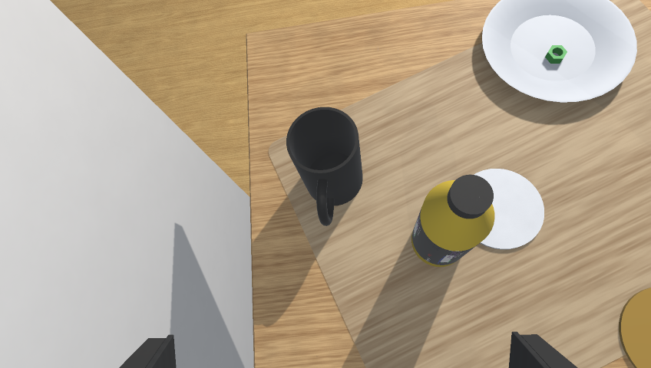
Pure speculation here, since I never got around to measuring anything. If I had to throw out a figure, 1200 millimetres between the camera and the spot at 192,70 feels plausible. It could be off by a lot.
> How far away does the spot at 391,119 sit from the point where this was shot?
The depth at the spot at 391,119 is 501 millimetres.
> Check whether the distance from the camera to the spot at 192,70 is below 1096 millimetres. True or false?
false
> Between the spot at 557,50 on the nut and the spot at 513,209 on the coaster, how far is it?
The Euclidean distance from the spot at 513,209 on the coaster to the spot at 557,50 on the nut measures 215 millimetres.
